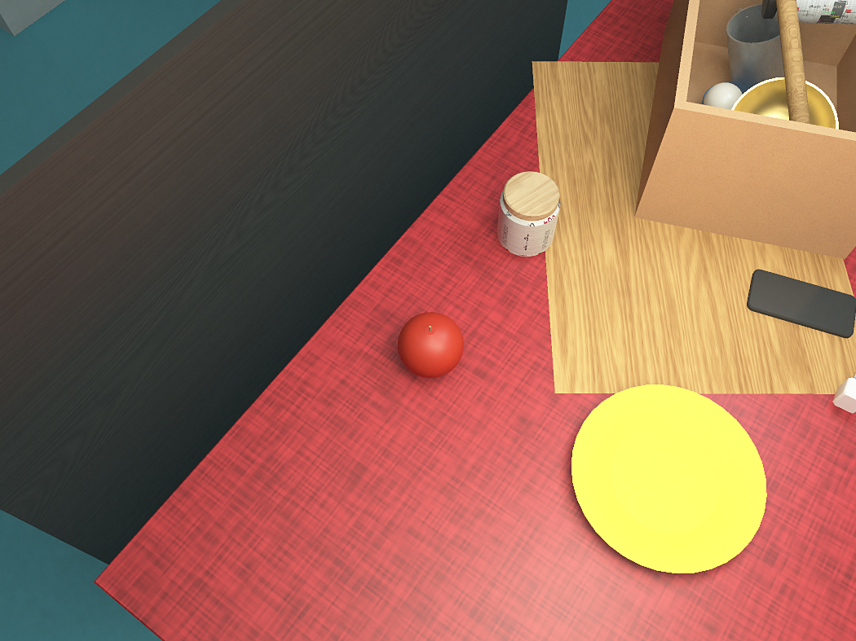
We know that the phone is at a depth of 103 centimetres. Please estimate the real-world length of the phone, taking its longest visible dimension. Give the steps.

Distance = 103.0 cm (given)
Edges: (749, 288), (855, 318)
Size in the image = sqrt((855 - 749)^2 + (318 - 288)^2) = 110 px
Focal length ≈ 760 px
Physical size = distance * size in the image / focal length = 103.0 * 110 / 760 = 14.9 cm
